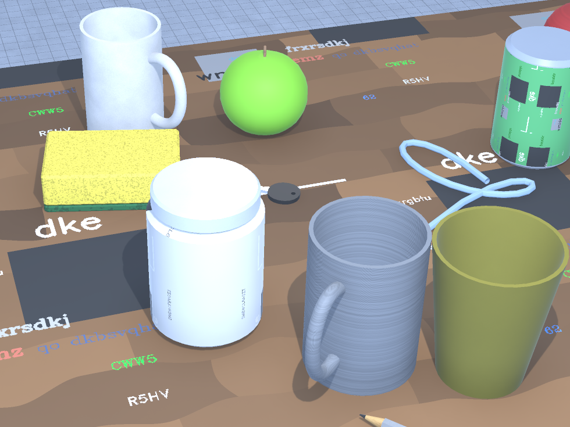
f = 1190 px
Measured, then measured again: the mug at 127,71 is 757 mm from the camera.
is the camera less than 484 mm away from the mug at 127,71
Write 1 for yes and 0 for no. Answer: 0
